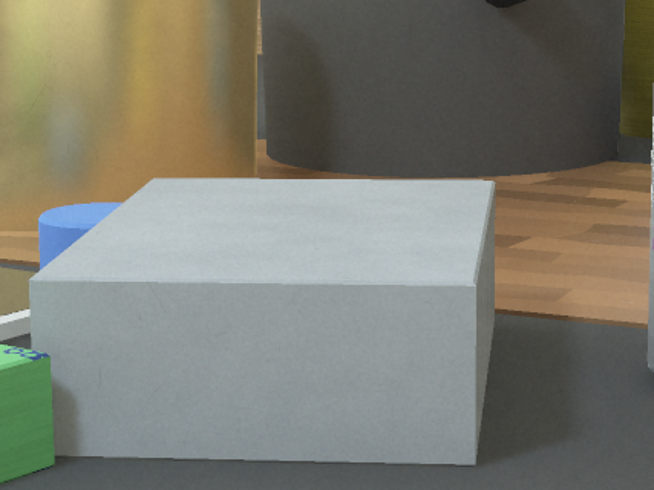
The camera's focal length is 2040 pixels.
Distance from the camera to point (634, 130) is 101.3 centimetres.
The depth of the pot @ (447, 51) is 87 centimetres.
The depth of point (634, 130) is 101.3 centimetres.
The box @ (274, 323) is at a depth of 46.9 centimetres.
